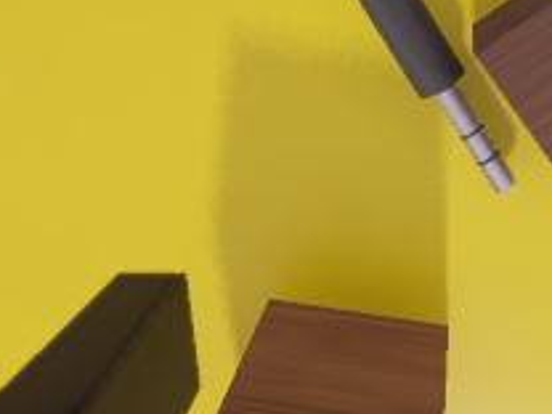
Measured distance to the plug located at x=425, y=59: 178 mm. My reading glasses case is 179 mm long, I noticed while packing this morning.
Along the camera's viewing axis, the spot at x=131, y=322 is 103 mm out.
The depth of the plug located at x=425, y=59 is 178 mm.
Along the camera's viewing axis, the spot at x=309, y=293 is 221 mm out.
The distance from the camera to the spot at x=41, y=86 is 214 mm.
